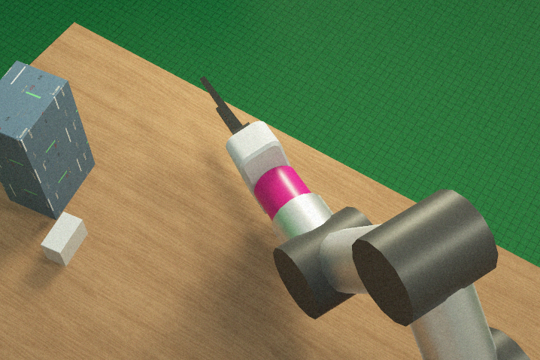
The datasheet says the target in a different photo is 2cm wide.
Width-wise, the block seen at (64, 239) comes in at 3.8cm.
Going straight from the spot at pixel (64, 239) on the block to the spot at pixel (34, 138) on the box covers 12.8cm.
